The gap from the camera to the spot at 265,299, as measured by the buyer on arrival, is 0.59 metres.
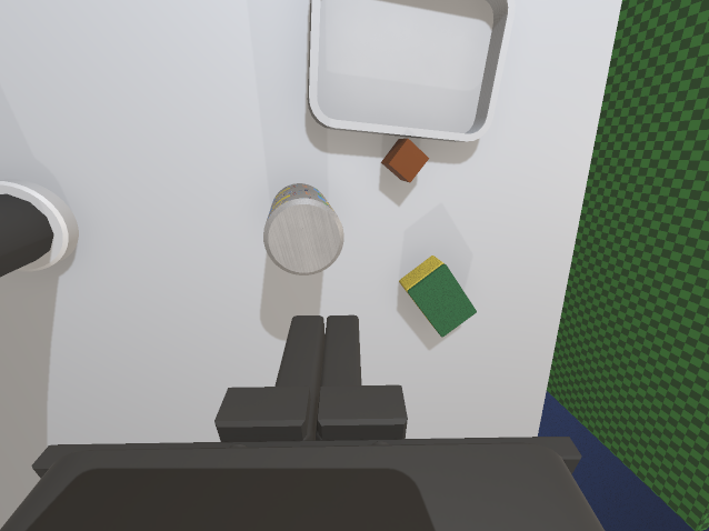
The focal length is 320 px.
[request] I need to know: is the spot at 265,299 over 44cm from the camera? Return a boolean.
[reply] True
